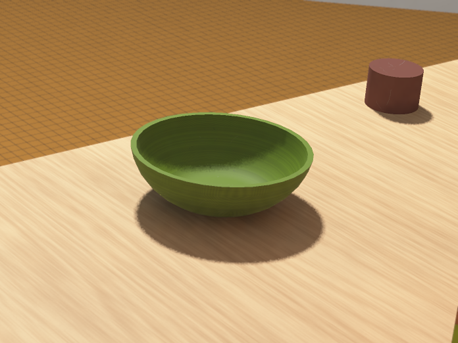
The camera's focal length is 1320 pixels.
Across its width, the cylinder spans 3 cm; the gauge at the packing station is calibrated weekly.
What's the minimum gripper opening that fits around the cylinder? 3 cm
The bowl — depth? 64.3 cm from the camera.
